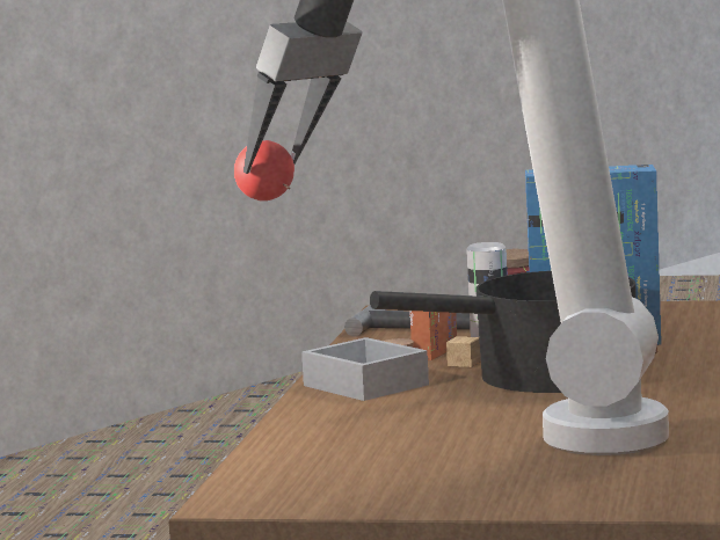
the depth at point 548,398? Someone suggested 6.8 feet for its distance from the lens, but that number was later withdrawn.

8.6 feet.

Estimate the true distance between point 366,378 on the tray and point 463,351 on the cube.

0.6 feet.

